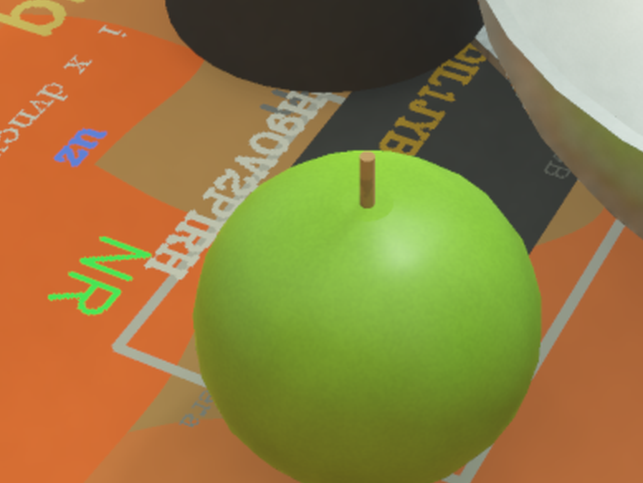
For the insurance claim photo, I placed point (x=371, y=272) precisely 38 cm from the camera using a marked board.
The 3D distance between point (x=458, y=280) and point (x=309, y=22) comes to 14.2 cm.
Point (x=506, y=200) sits 49.4 cm from the camera.
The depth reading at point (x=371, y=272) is 38 cm.
